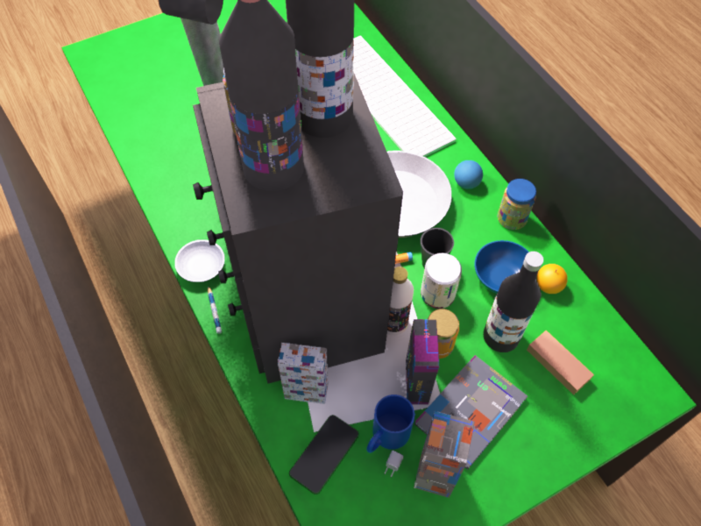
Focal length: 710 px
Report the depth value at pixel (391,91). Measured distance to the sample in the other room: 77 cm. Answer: Around 181.6 cm.
